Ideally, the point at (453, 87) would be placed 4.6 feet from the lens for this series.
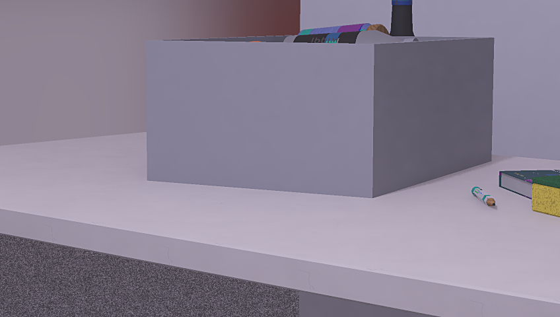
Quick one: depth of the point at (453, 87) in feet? 5.3
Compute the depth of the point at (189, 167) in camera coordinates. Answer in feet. 5
